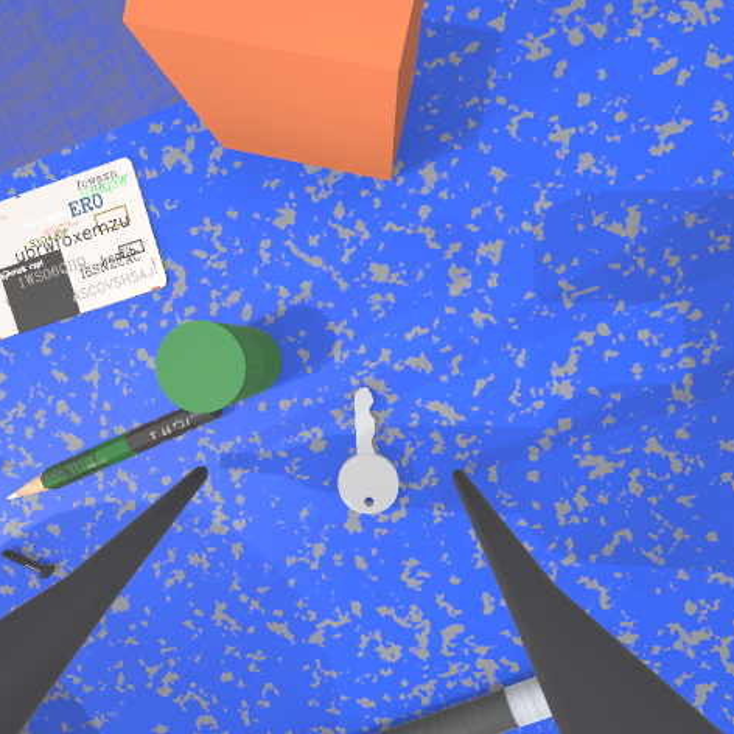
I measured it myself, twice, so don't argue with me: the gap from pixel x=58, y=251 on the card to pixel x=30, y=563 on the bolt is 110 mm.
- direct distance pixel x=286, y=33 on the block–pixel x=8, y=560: 186 mm
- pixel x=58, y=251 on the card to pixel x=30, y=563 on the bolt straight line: 110 mm
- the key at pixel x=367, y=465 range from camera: 106 mm
